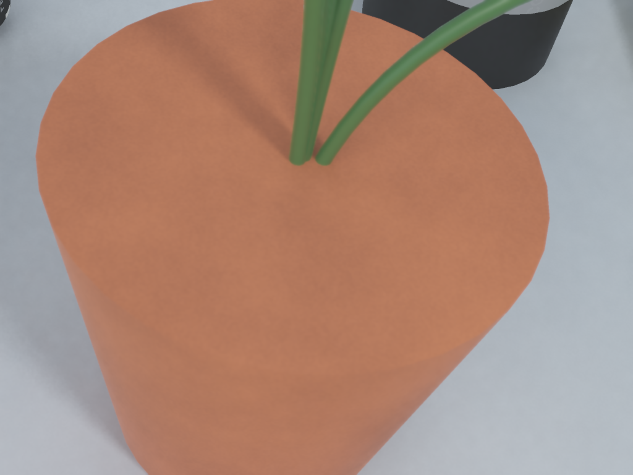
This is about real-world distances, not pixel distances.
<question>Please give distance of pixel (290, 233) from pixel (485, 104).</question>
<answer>0.07 meters.</answer>
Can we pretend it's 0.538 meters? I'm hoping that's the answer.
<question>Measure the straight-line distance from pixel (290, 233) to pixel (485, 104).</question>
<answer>0.07 meters.</answer>
